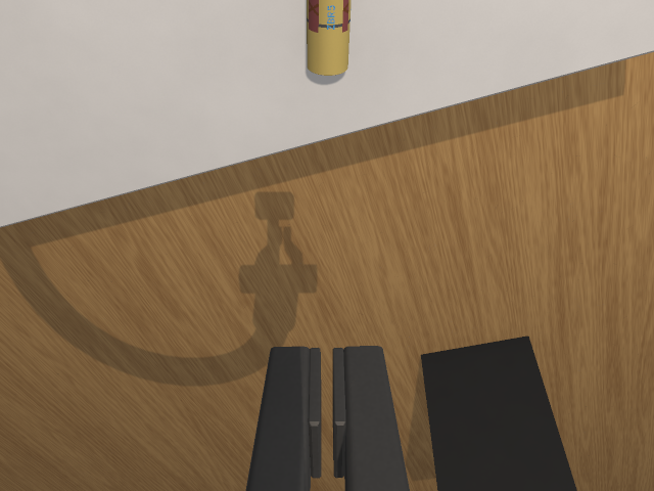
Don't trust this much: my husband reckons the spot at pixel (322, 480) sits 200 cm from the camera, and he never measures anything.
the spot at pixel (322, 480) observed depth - 193 cm
